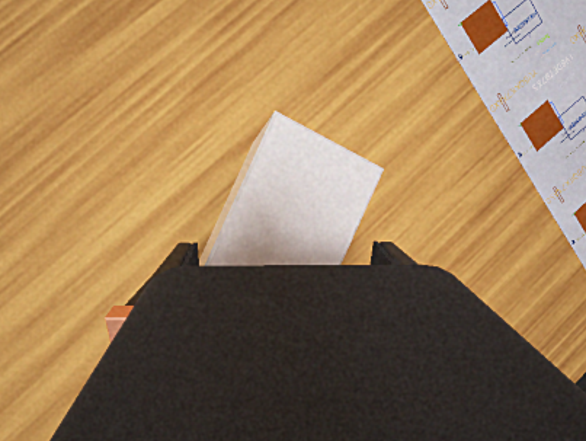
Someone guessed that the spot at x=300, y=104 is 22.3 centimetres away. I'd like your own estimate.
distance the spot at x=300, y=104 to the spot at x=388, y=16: 8.1 centimetres.
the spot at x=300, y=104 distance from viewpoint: 19.6 centimetres.
